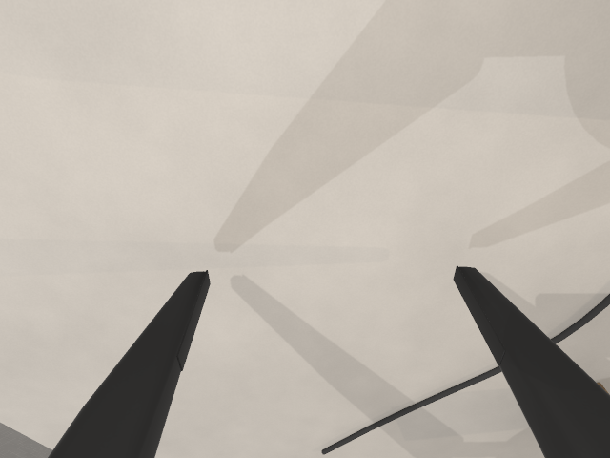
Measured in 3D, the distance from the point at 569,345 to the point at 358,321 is 11.6 centimetres.
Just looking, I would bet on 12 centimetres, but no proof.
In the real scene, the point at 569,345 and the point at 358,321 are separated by 11.6 centimetres, point to point.
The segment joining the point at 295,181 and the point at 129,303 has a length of 10.5 centimetres.
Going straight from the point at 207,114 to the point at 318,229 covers 6.4 centimetres.
